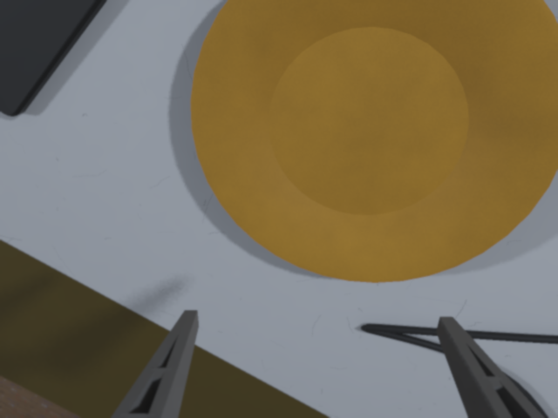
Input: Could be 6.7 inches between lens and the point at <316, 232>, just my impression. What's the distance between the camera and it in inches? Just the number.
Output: 9.3
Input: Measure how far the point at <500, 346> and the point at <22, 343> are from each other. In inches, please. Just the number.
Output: 16.2
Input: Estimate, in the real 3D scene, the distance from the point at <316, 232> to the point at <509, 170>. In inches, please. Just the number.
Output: 4
